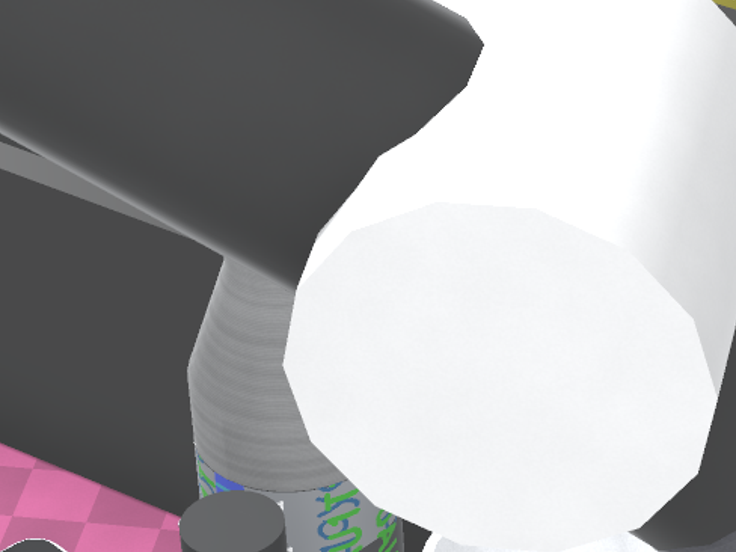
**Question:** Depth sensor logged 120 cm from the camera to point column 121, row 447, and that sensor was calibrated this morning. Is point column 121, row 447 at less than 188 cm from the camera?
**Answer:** Yes

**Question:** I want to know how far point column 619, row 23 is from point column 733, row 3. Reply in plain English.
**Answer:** Taking depth into account, point column 619, row 23 and point column 733, row 3 are 47.4 cm apart.

